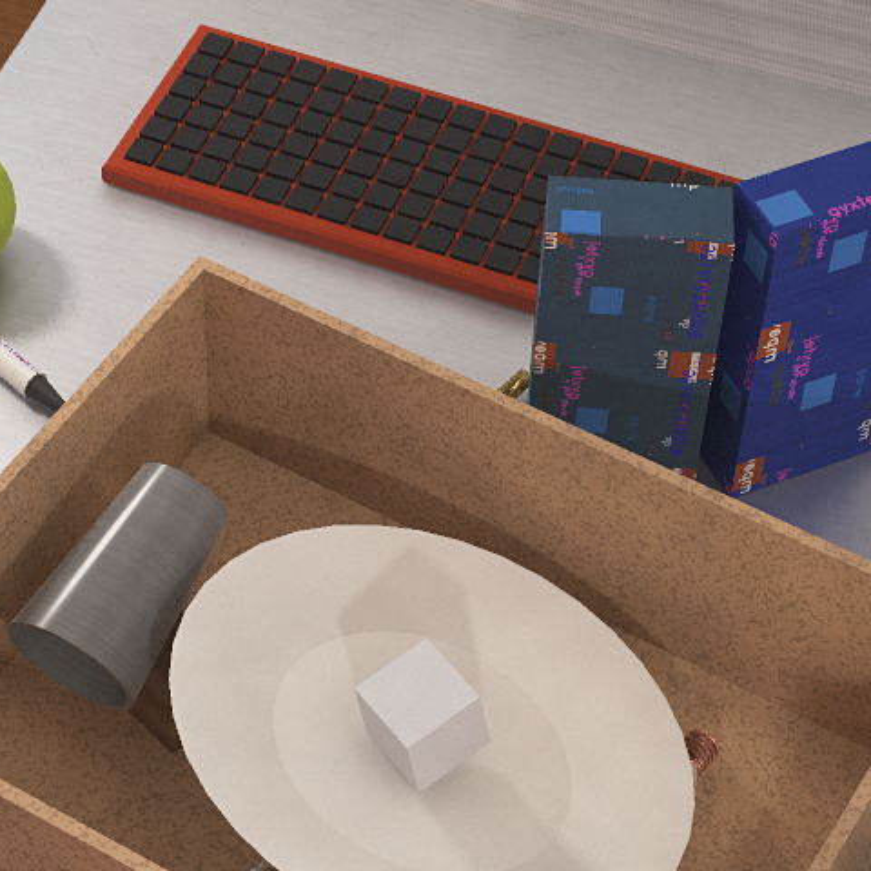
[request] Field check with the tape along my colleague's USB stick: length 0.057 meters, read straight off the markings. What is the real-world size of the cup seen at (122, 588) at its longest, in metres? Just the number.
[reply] 0.112
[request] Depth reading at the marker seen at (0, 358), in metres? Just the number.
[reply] 1.457
